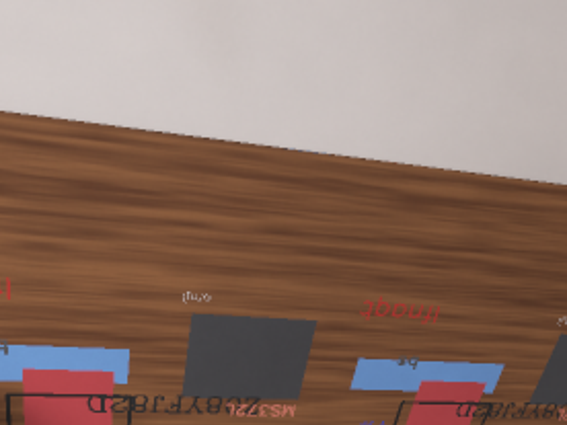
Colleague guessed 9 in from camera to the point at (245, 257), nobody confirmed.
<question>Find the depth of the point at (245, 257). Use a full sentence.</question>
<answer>The point at (245, 257) is at a depth of 7.7 in.</answer>
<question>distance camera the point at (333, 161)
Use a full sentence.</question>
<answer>The point at (333, 161) sits 7.5 in from the camera.</answer>
